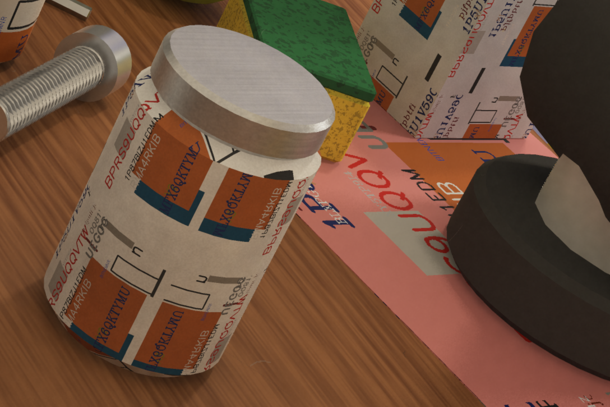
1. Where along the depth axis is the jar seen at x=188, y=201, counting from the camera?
78.1 cm.
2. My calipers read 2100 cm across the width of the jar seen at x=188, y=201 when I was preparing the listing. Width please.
That 2100 cm doesn't fit this picture. I'd estimate 7.1 cm.
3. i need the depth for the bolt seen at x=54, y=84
93.7 cm.
